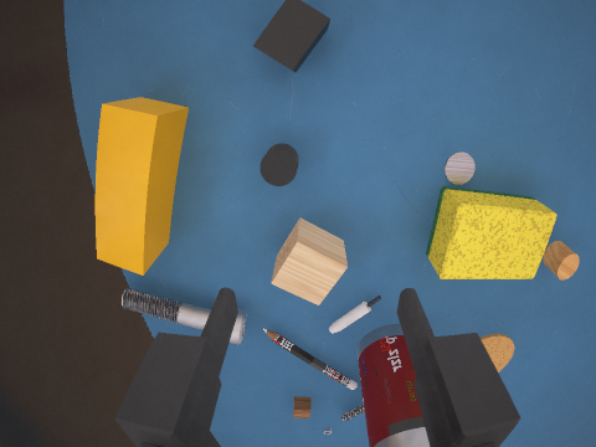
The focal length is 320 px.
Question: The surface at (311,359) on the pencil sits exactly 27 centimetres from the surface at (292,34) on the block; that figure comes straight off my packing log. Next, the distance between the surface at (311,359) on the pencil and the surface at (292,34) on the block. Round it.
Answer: 27 centimetres

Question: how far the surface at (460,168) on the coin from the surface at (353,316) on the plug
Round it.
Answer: 15 centimetres

